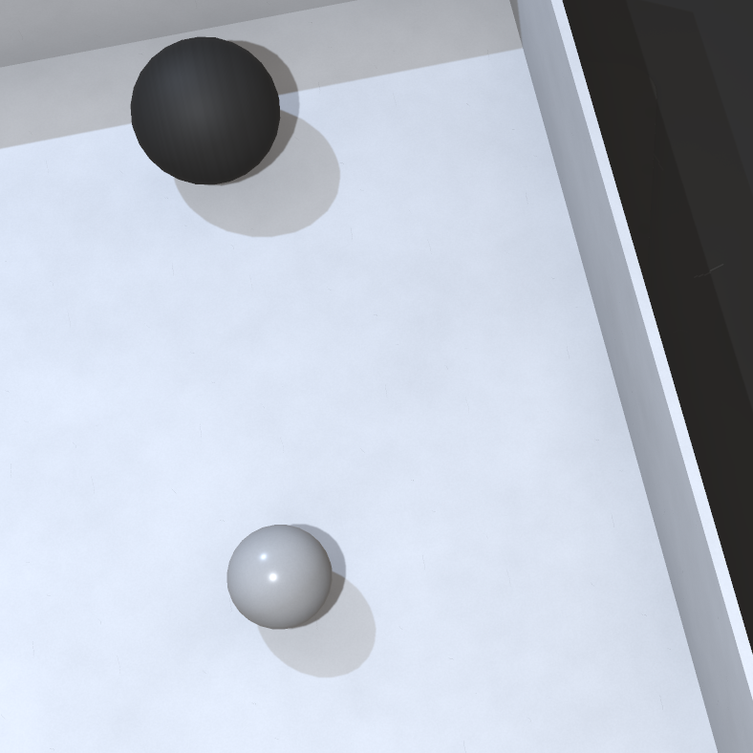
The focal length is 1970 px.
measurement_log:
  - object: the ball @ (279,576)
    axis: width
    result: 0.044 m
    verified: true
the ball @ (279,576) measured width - 0.044 m
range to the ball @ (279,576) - 0.823 m
